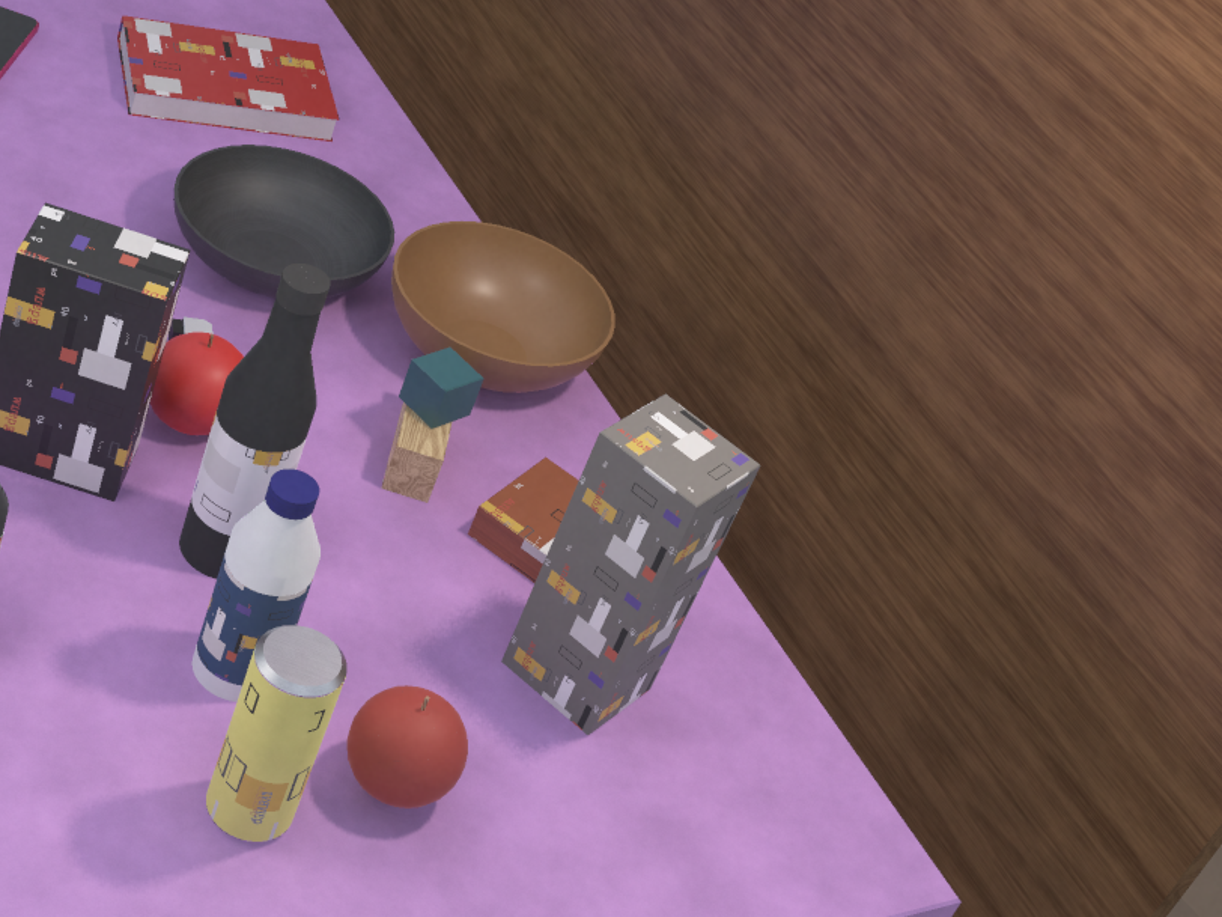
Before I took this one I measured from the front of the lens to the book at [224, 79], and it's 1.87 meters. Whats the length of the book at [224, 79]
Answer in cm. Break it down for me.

Distance ≈ 187.0 cm, as given
Opposite edges: (123, 64), (331, 92)
Size in pixels = sqrt((331 - 123)^2 + (92 - 64)^2) = 210 px
Focal length ≈ 2150 px
Real size = distance * size in pixels / focal length = 187.0 * 210 / 2150 = 18.3 cm
